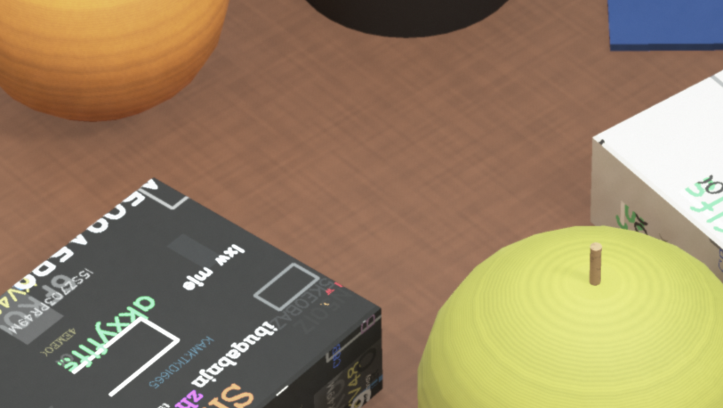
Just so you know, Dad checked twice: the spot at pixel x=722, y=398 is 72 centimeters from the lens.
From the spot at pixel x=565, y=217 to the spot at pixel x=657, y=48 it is 6 centimeters.
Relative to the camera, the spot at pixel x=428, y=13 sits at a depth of 86 centimeters.
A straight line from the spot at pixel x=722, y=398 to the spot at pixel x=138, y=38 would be 16 centimeters long.
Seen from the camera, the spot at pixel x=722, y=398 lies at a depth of 72 centimeters.
